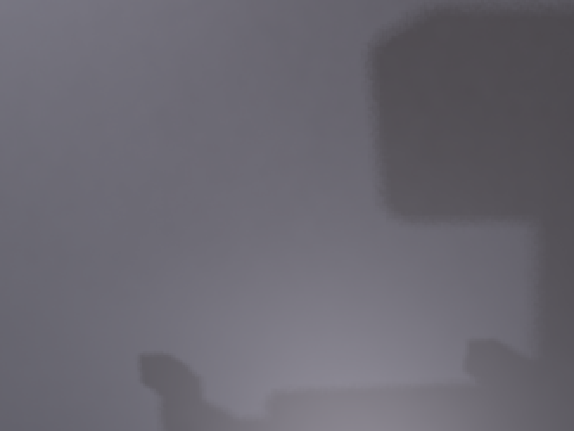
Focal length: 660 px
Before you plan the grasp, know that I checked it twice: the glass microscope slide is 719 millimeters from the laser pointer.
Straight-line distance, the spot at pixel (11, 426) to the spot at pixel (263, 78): 129 millimeters.
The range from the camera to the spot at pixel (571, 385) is 210 millimeters.
